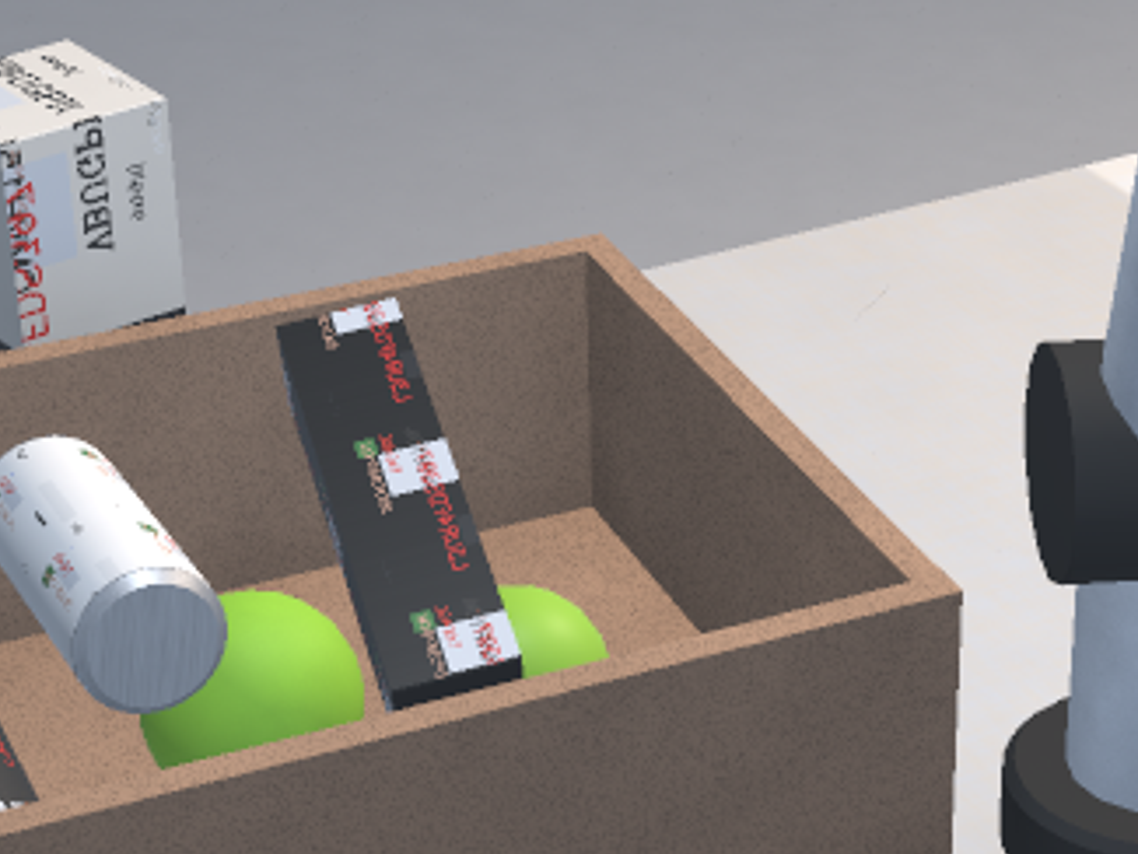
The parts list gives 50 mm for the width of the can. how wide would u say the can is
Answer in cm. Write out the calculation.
True span ~ 5.0 cm (from the question)
So the width is 5.0 cm.
